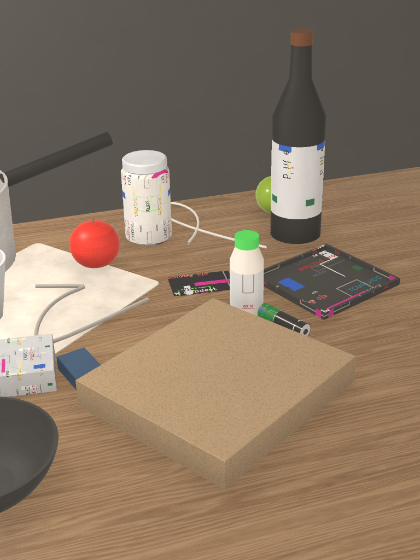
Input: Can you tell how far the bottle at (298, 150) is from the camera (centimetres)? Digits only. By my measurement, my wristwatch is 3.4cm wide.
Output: 119.3
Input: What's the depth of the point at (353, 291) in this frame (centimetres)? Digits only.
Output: 112.9
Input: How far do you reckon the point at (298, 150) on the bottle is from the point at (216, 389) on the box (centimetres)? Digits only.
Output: 44
